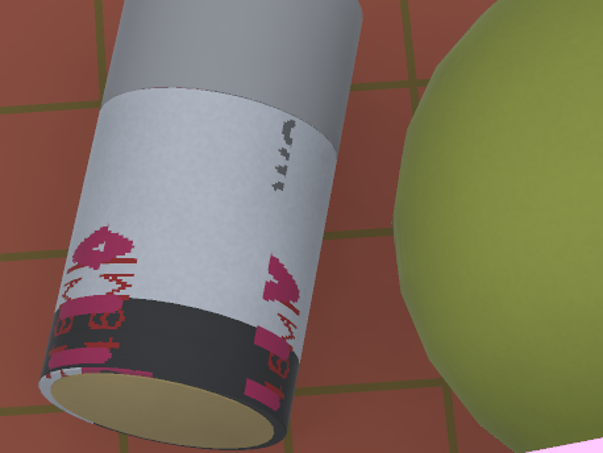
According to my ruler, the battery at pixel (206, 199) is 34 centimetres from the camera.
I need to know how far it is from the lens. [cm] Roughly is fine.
34 centimetres
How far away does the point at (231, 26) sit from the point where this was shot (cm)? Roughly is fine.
35 centimetres
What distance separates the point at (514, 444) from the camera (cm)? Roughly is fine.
33 centimetres
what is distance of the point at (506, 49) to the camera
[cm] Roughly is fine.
32 centimetres
